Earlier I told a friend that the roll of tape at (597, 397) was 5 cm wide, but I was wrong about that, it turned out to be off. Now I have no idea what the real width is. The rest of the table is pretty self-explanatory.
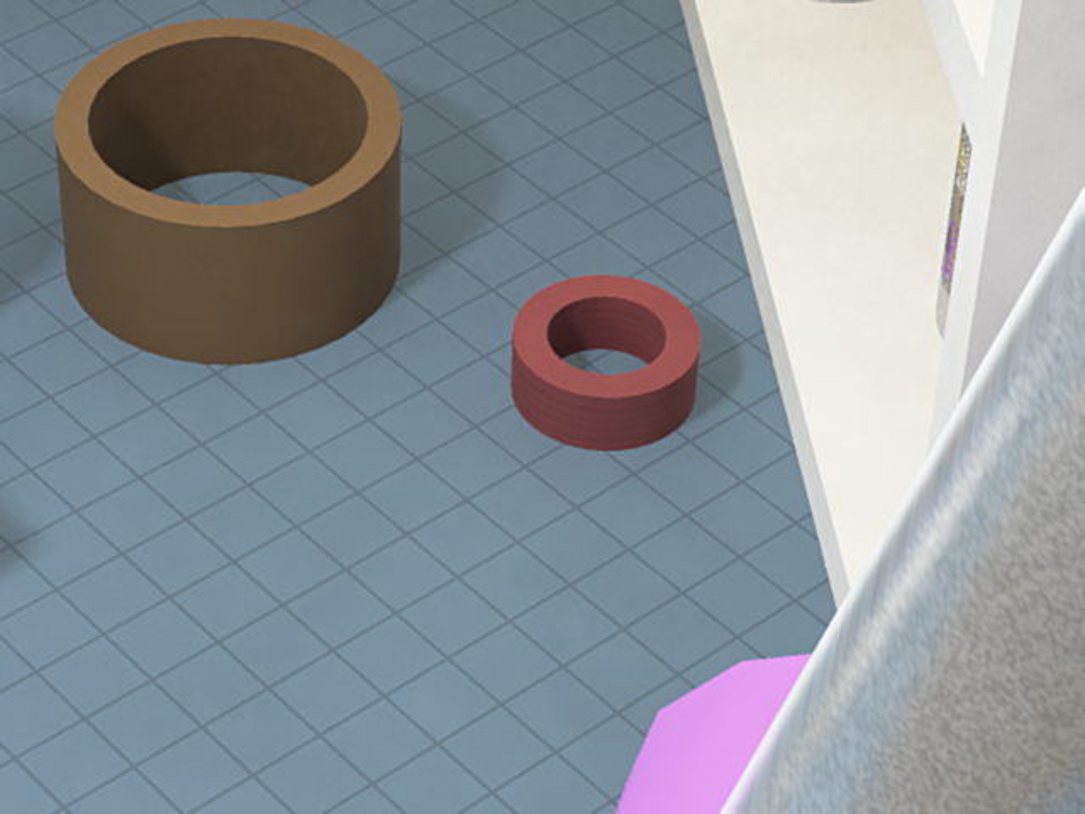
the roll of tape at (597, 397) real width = 4.9 cm
